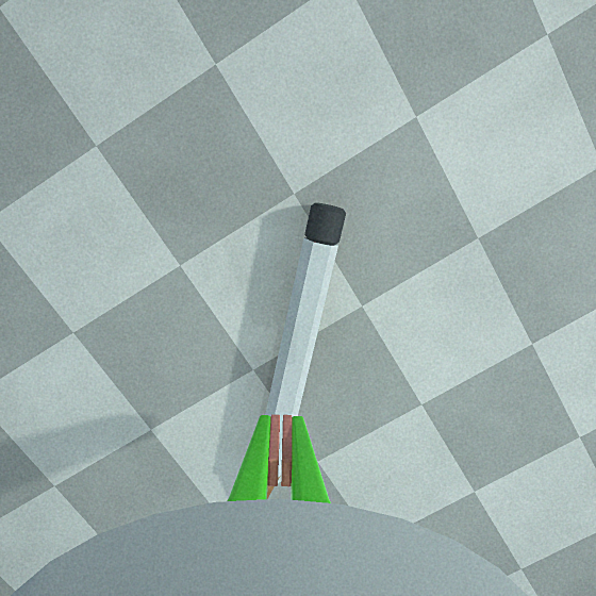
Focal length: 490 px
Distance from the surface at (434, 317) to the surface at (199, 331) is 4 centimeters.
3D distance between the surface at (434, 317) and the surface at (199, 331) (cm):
4
